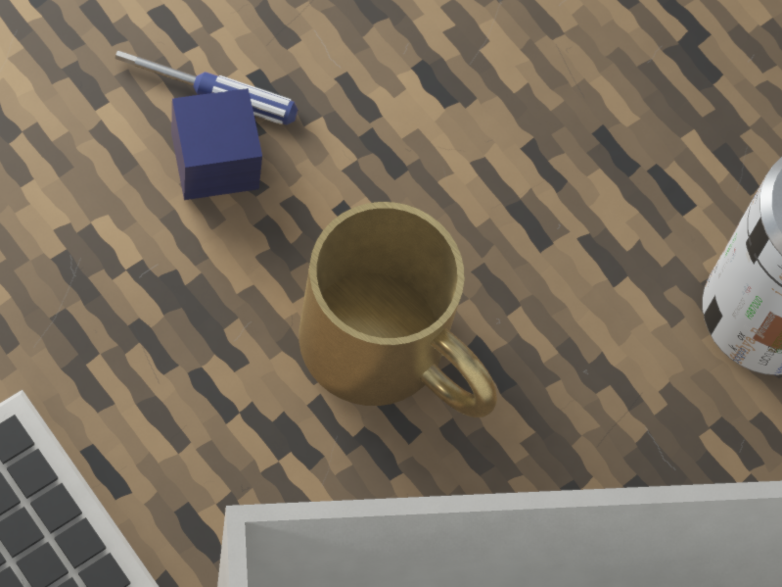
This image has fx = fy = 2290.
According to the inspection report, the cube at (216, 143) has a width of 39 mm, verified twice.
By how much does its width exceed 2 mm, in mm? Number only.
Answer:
37
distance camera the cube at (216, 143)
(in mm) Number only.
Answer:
1065
